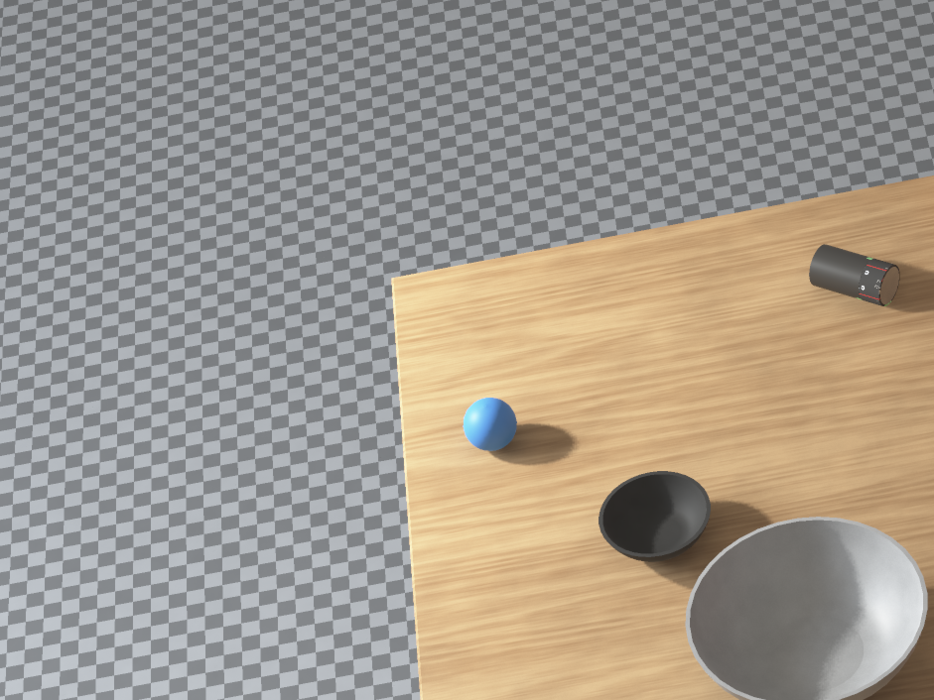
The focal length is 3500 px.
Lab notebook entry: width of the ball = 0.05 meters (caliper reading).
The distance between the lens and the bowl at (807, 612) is 3.15 meters.
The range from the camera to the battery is 3.4 meters.
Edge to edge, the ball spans 0.05 meters.
